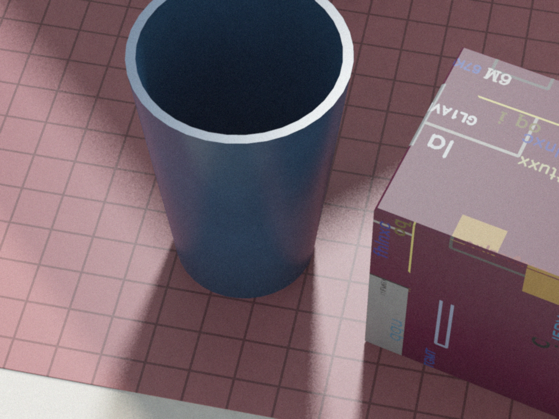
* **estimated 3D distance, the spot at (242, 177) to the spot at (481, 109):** 78 millimetres
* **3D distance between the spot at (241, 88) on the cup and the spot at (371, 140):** 70 millimetres
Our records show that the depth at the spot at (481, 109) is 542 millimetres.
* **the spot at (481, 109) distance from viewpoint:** 542 millimetres
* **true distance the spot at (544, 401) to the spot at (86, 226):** 167 millimetres
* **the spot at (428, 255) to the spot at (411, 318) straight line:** 38 millimetres
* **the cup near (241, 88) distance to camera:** 579 millimetres
